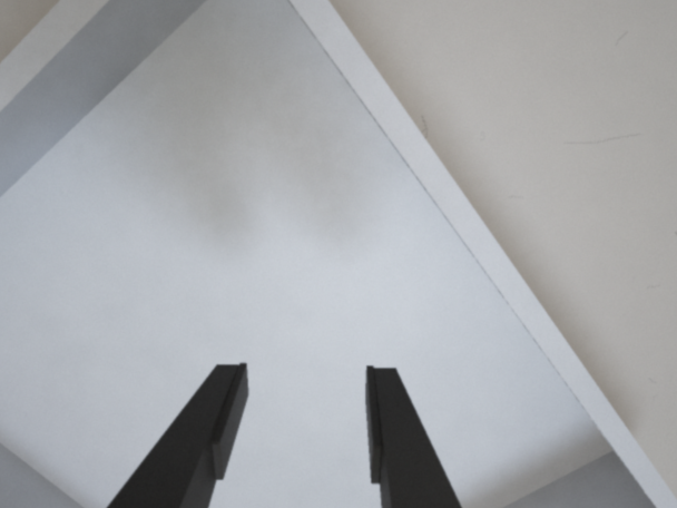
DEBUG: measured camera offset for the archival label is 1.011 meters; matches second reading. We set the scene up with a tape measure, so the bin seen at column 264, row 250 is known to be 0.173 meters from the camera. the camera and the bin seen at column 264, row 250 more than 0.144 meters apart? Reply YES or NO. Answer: YES
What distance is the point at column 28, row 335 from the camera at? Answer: About 0.186 meters
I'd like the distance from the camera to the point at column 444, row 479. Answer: About 0.088 meters
